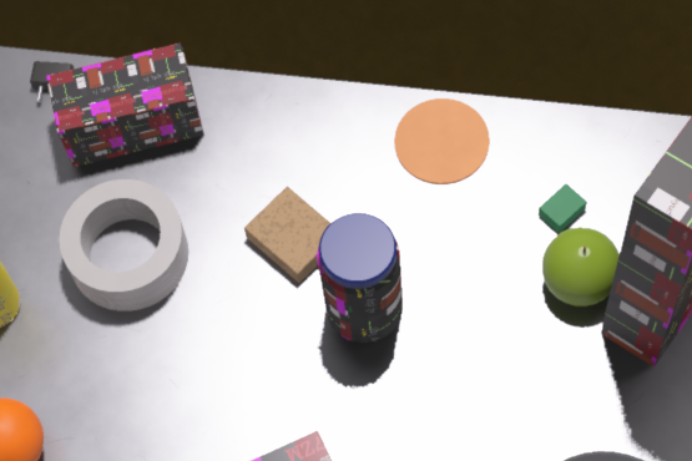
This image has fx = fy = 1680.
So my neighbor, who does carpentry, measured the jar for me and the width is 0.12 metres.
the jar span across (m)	0.12
